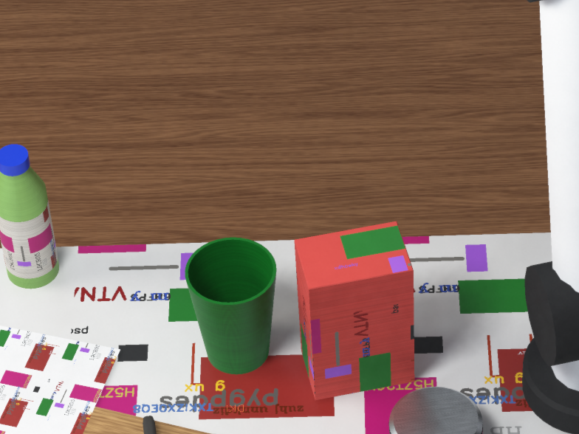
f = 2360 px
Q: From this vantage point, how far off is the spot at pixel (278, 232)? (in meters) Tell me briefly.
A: It's roughly 3.23m from the lens.
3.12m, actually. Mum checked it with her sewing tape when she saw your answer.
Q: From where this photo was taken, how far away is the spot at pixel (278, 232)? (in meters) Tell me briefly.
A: Depth: 3.12m.
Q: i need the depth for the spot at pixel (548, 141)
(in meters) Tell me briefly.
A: The depth is 1.95m.
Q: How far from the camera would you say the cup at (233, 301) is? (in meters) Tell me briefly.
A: The depth is 2.17m.
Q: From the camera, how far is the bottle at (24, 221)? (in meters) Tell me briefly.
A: 2.18m.
